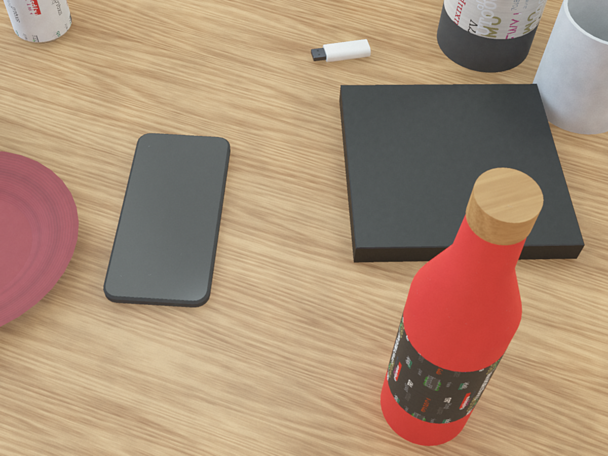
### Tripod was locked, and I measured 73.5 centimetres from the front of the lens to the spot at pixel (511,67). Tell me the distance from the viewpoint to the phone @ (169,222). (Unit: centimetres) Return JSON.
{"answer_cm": 61.4}

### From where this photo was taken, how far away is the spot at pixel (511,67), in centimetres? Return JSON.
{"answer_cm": 73.5}

